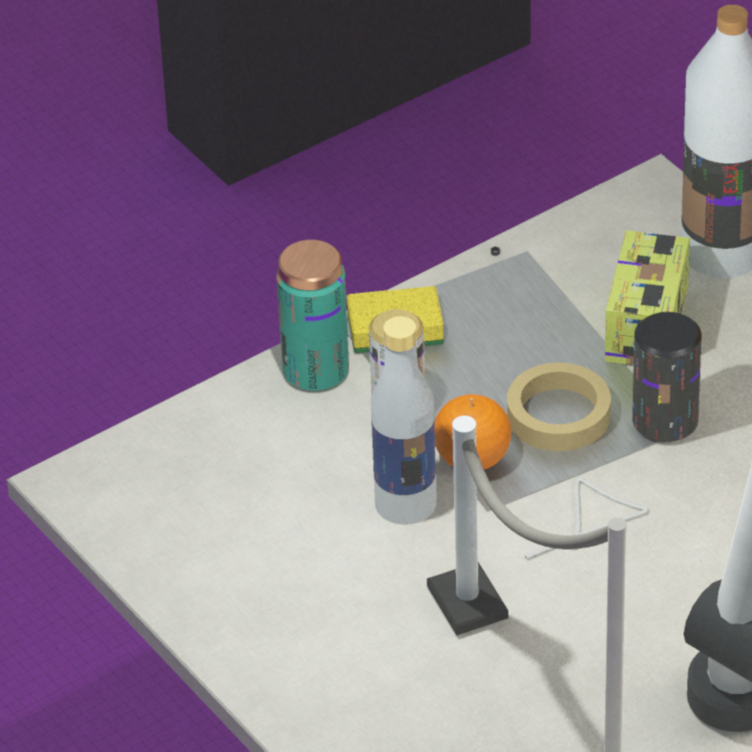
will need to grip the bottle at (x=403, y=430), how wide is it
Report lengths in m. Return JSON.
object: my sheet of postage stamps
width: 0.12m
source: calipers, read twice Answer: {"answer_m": 0.06}
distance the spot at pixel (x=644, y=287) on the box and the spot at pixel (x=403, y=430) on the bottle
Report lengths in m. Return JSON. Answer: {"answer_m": 0.35}
